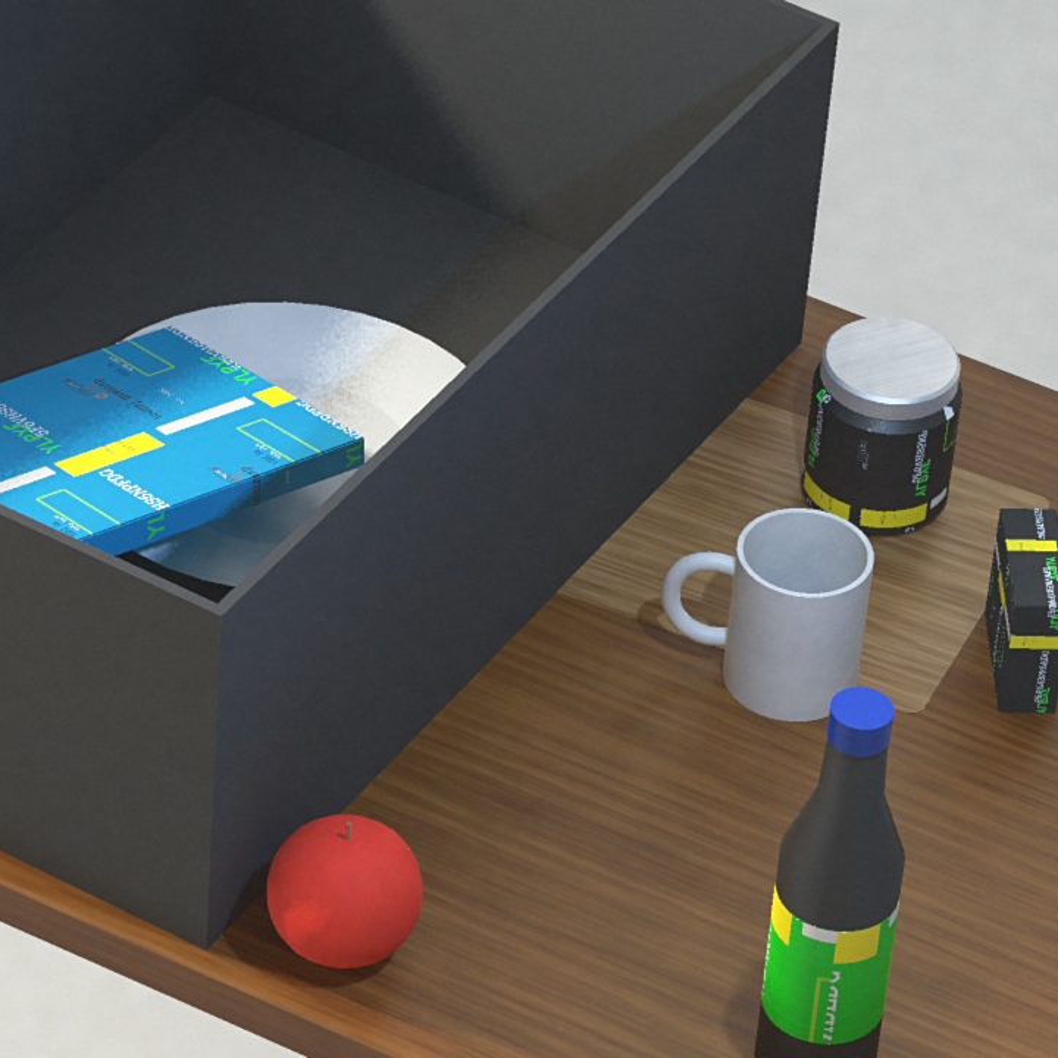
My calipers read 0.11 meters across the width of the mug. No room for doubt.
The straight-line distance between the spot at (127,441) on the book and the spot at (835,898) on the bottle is 0.55 meters.
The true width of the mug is 0.11 meters.
